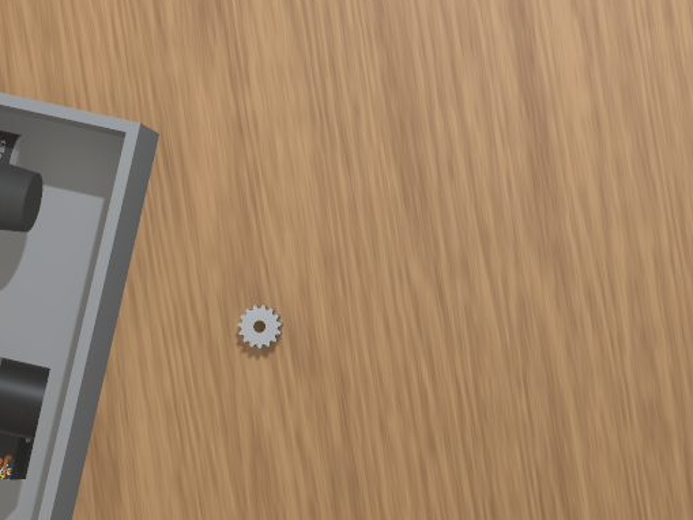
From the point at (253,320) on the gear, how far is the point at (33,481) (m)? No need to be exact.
0.2 metres
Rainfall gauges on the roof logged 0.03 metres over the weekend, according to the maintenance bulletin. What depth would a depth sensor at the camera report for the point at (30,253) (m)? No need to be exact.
2.6 metres
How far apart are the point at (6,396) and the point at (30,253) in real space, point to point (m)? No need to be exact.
0.2 metres
